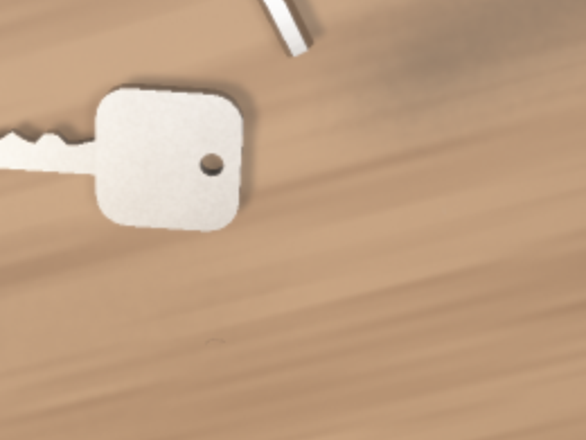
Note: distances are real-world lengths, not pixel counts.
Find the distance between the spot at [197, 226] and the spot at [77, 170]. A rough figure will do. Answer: 0.02 metres
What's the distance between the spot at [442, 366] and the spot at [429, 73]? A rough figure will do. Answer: 0.05 metres
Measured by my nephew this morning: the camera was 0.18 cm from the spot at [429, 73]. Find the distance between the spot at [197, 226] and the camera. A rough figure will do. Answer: 0.19 metres
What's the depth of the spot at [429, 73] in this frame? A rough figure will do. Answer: I think there's been a mix-up: it looks like 0.18 metres, not 0.18 cm.
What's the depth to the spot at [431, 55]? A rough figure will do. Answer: 0.18 metres
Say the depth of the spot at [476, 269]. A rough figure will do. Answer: 0.19 metres
